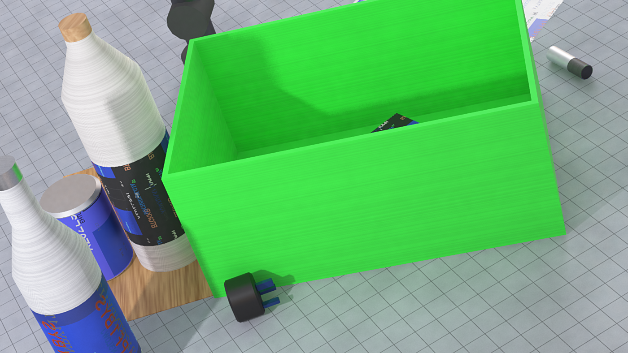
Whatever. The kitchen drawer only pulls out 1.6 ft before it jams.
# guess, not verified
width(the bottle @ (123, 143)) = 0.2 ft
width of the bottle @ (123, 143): 0.3 ft
